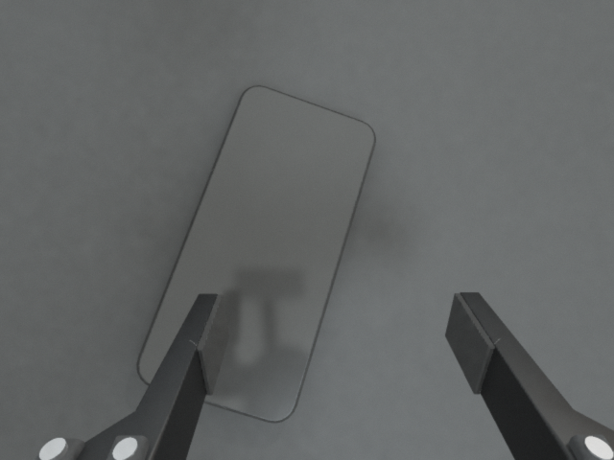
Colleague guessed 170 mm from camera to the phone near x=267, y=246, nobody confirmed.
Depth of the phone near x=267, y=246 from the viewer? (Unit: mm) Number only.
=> 162
